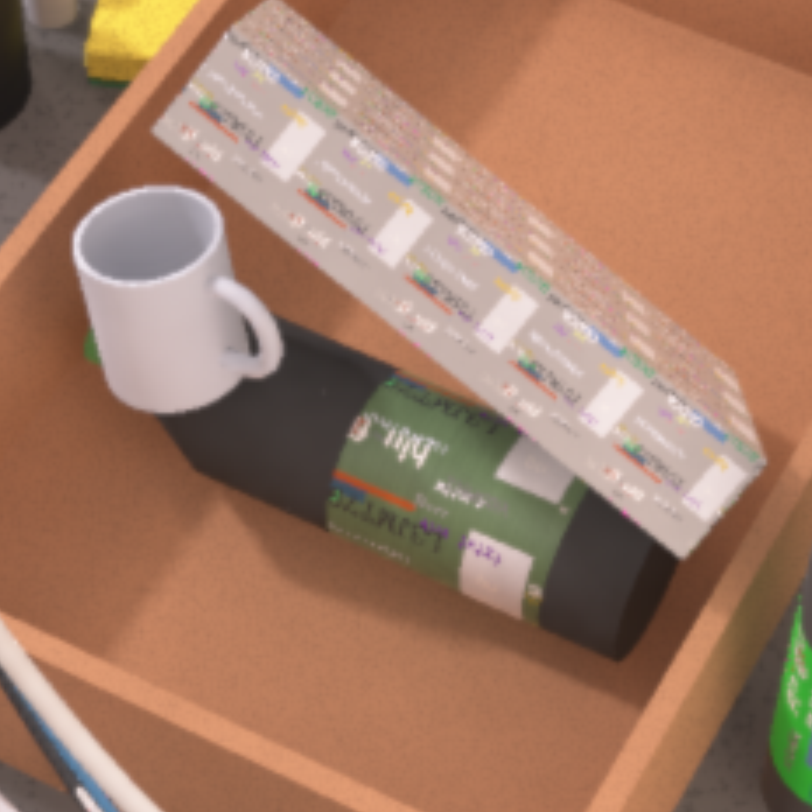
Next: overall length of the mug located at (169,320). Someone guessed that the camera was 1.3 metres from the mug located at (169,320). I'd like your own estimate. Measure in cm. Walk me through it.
Depth ≈ 138.0 cm
Edges: (113, 197), (213, 398)
Size in the image = √((213 - 113)² + (398 - 197)²) = 225 px
Focal length ≈ 2920 px
Actual size = depth · size in the image / focal length = 138.0 · 225 / 2920 = 10.6 cm
